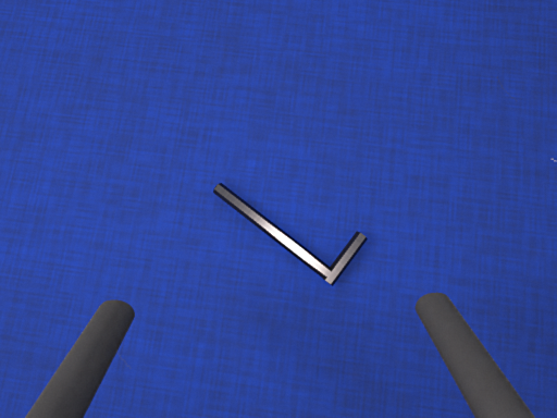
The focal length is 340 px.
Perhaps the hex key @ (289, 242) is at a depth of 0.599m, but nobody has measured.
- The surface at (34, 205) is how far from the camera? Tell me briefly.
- The depth of the surface at (34, 205) is 0.177m.
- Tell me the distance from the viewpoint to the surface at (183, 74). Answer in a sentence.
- The distance from the camera to the surface at (183, 74) is 0.187m.
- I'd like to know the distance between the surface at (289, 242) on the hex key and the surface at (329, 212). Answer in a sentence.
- Between the surface at (289, 242) on the hex key and the surface at (329, 212), the distance is 0.026m.
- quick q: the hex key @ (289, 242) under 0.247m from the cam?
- yes
